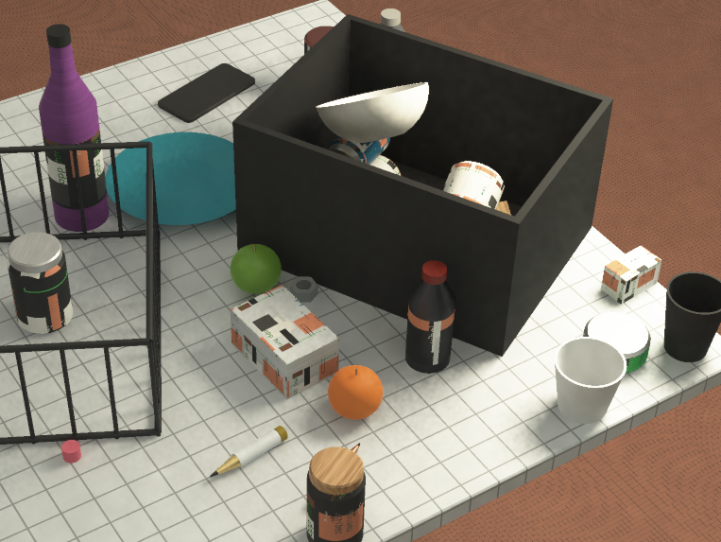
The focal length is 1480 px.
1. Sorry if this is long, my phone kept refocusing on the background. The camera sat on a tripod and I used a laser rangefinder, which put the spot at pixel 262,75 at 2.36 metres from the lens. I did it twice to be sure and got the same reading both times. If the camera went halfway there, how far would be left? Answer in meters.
1.18
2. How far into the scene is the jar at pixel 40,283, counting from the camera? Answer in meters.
1.84
